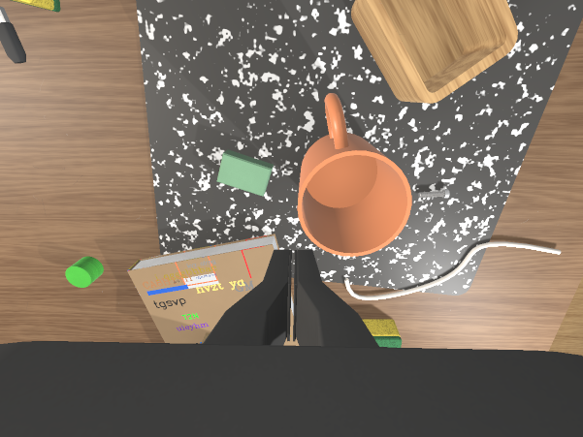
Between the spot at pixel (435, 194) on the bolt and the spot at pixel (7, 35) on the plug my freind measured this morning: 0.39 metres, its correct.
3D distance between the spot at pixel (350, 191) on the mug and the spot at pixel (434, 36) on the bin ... 0.14 metres
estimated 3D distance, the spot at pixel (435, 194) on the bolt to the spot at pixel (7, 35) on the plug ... 0.39 metres
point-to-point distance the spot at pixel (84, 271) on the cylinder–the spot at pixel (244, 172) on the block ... 0.21 metres
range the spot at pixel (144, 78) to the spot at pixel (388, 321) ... 0.35 metres
